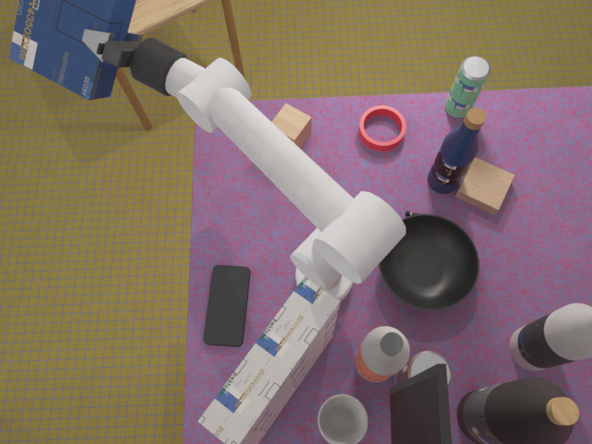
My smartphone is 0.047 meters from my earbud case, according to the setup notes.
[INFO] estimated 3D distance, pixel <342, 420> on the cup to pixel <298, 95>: 1.327 meters
